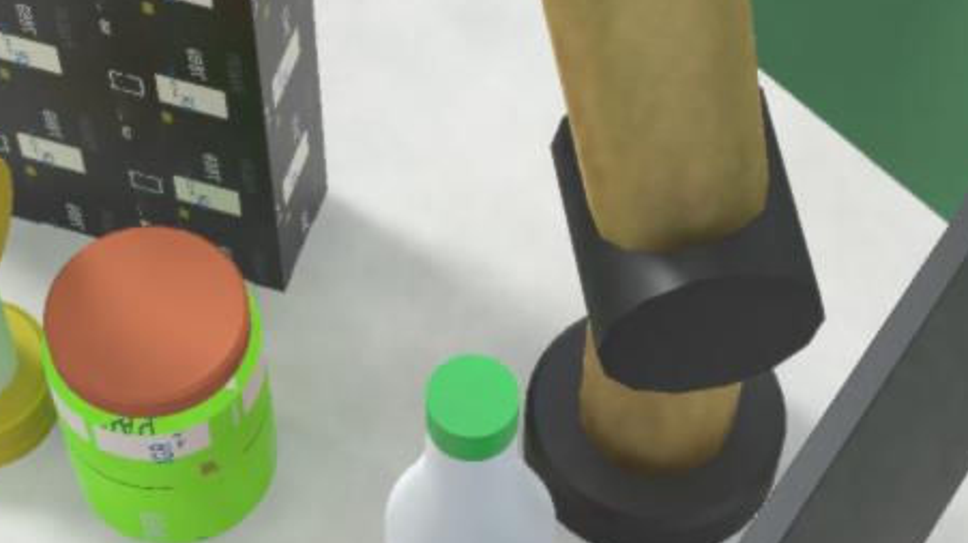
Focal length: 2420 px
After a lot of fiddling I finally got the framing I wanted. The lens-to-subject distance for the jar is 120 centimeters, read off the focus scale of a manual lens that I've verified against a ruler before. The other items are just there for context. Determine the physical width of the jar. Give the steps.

Distance = 120.0 cm (as stated)
Opposite edges: (59, 411), (265, 359)
Size in the image = √((265 − 59)² + (411 − 359)²) = 212 px
Actual size = distance × size in the image ÷ focal length = 120.0 × 212 ÷ 2420 = 10.5 cm
